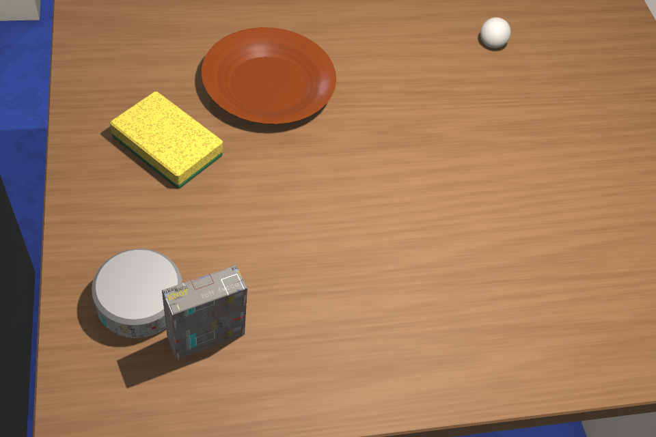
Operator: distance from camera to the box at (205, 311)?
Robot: approx. 708mm
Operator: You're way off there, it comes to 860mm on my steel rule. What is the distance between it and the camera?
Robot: 860mm
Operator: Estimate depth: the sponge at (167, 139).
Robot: approx. 1070mm
